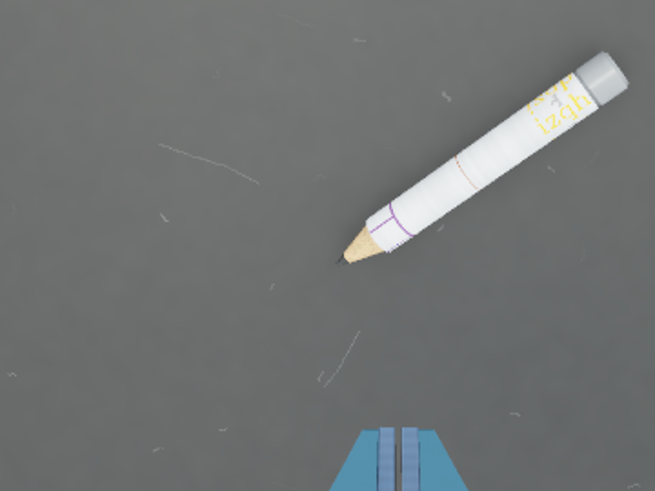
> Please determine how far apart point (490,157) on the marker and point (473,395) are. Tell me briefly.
Straight-line distance, point (490,157) on the marker to point (473,395): 0.091m.
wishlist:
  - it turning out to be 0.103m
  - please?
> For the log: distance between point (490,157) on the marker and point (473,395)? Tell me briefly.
The distance from point (490,157) on the marker to point (473,395) is 0.091m.
